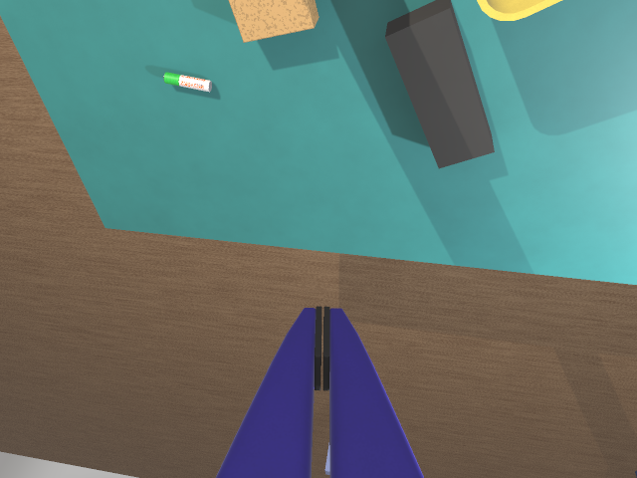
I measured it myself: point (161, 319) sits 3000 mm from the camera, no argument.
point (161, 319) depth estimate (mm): 3000
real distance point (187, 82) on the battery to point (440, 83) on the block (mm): 319
